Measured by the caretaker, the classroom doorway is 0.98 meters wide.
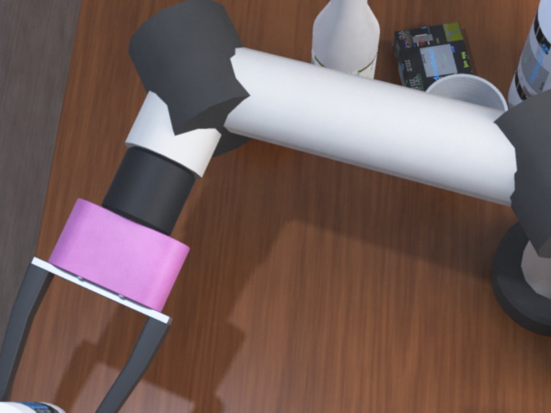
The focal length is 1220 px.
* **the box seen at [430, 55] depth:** 1.206 meters.
